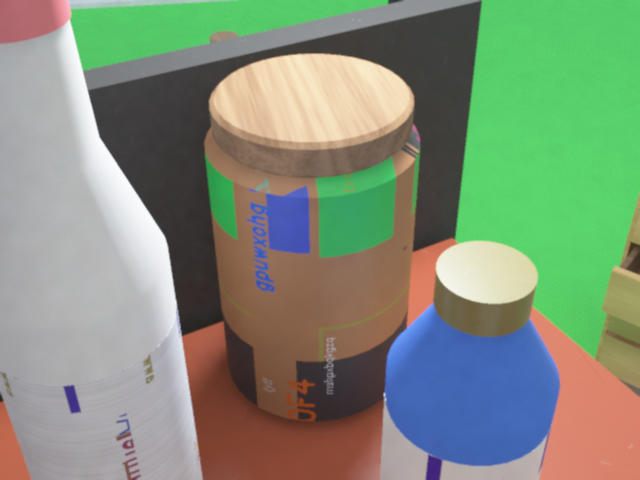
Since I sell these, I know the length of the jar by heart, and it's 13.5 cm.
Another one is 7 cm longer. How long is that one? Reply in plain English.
It works out to 20.5 cm.
